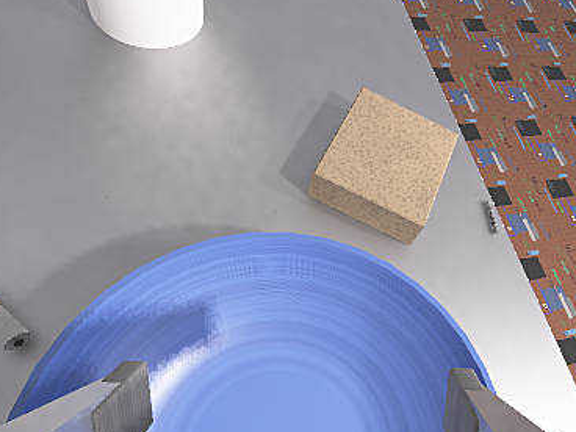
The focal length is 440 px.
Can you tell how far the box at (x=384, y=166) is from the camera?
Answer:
9.7 inches.
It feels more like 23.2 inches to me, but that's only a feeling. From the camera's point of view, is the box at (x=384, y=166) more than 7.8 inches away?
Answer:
Yes.
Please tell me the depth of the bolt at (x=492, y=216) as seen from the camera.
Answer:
10.3 inches.
